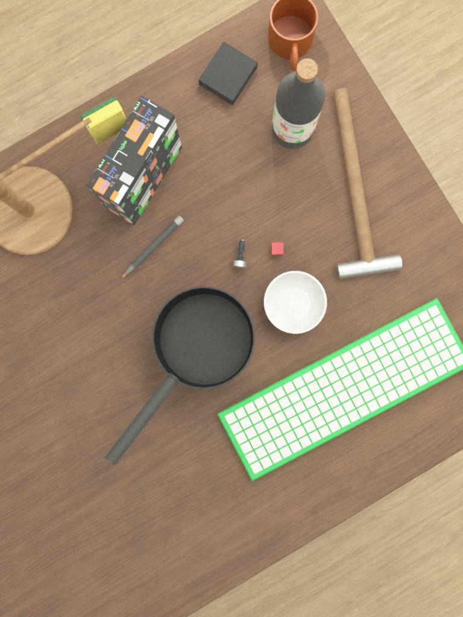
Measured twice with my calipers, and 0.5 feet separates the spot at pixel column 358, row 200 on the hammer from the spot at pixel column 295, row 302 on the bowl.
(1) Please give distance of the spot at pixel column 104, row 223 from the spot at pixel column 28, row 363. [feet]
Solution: It comes to 0.7 feet.
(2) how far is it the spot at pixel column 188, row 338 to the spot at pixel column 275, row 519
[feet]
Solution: 0.8 feet
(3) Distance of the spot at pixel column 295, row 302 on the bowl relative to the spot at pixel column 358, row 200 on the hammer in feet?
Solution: It's 0.5 feet.
